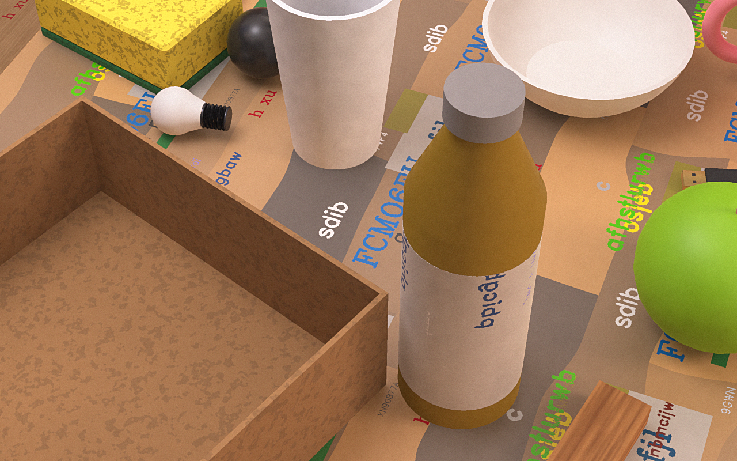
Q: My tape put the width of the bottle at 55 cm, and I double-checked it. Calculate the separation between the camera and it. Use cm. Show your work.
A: 55 cm can't be right, so I'll go by the picture.
True span ≈ 5.5 cm
Opposite edges: (401, 242), (539, 249)
Span in the image = sqrt((539 - 401)^2 + (249 - 242)^2) = 138 px
Focal length ≈ 1340 px
Depth = focal length * true span / span in the image = 1340 * 5.5 / 138 = 53.4 cm
